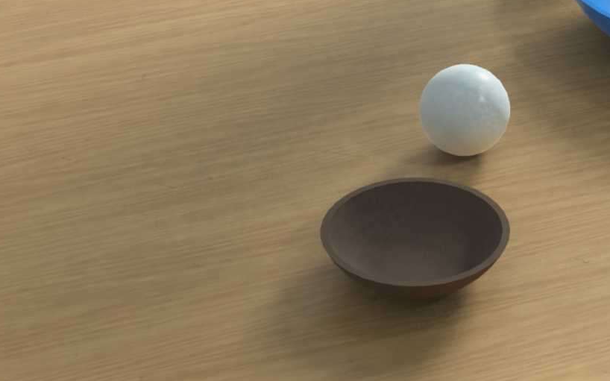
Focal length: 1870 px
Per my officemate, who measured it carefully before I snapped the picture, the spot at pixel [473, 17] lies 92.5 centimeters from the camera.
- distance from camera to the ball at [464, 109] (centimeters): 79.4
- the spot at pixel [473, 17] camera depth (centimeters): 92.5
